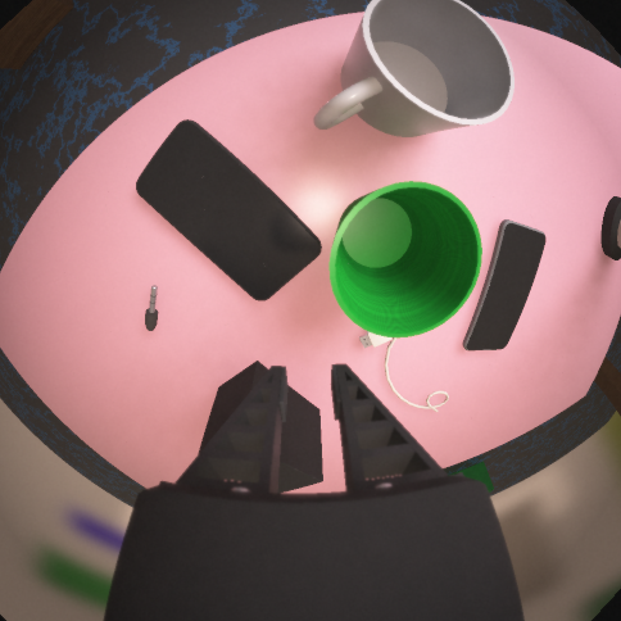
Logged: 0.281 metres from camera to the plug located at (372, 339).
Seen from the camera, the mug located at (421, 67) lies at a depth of 0.144 metres.
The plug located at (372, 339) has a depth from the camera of 0.281 metres.
